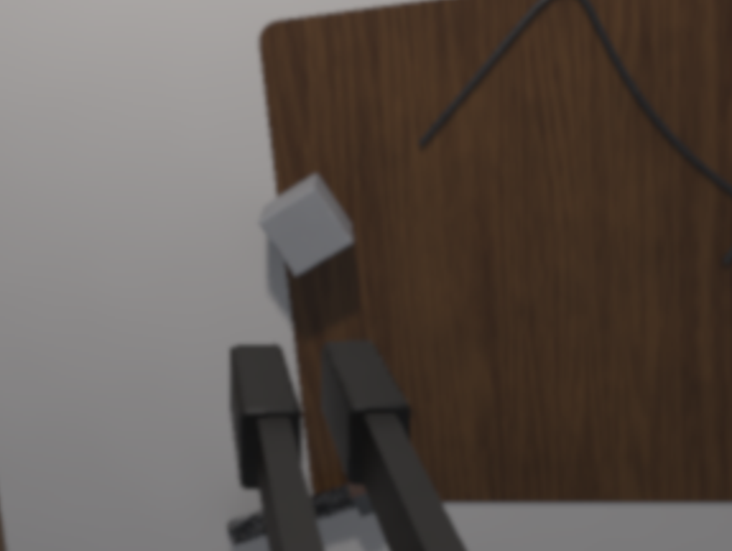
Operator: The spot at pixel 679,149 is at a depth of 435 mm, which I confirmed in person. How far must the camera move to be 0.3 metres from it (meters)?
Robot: Going by the figure you gave, it's 0.135 metres.
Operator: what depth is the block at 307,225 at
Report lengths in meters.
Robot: The distance between the lens and the block at 307,225 is 0.407 metres.
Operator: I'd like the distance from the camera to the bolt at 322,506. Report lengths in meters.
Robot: The depth of the bolt at 322,506 is 0.492 metres.
